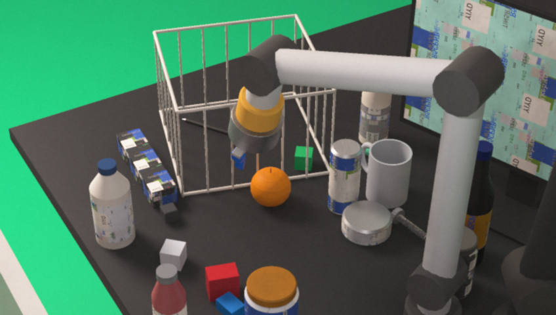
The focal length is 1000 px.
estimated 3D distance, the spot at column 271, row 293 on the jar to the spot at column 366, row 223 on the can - 0.3 metres
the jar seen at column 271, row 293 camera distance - 1.4 metres
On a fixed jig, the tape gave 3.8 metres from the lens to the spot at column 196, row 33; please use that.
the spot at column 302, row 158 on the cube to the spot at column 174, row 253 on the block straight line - 0.3 metres
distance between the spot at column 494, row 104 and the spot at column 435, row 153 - 0.2 metres
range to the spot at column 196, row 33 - 3.8 metres
